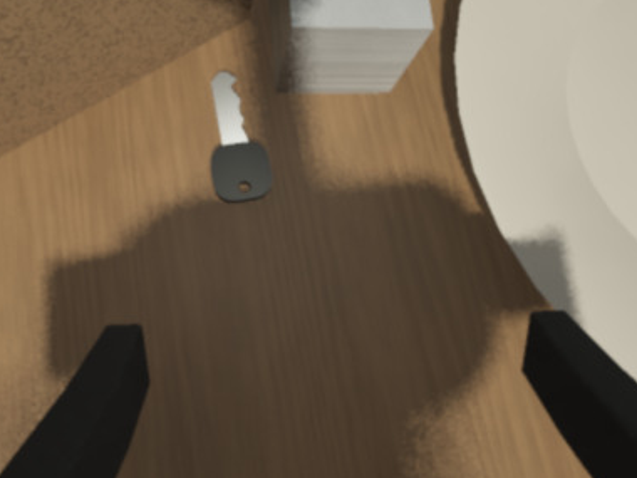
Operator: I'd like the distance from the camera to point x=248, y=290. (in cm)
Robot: around 16.9 cm
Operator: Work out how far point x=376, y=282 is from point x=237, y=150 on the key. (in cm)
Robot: around 6 cm
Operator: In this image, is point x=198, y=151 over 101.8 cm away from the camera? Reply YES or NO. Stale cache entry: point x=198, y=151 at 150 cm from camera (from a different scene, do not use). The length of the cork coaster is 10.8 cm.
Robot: NO
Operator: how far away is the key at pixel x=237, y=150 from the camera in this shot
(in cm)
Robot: around 17.2 cm
